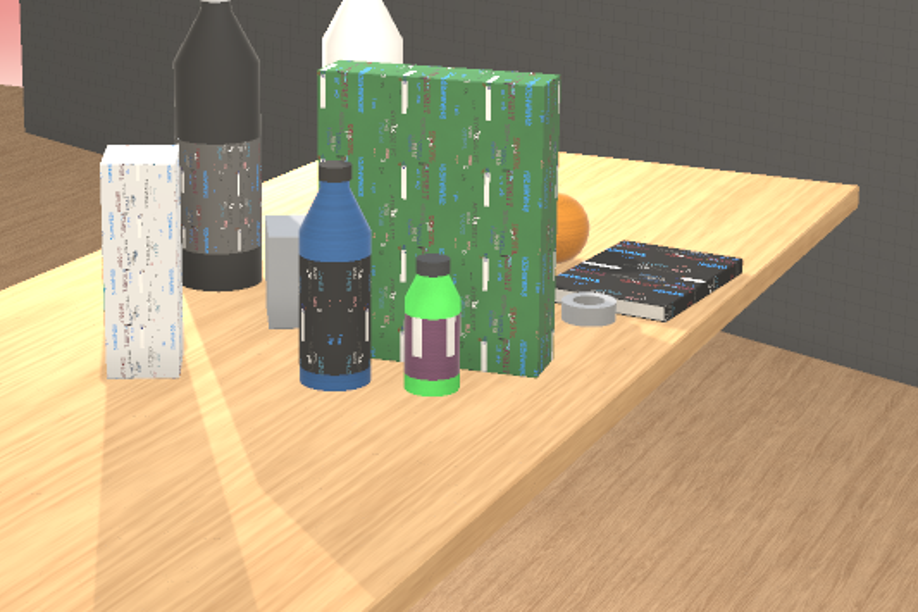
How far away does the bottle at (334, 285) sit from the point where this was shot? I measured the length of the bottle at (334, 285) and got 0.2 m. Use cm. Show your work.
True span = 20.0 cm, as given
Edge pixels: (334, 161), (334, 390)
Span in the image = 390 - 161 = 229 px
Focal length ~ 1970 px
Distance = focal length * true span / span in the image = 1970 * 20.0 / 229 = 172.1 cm
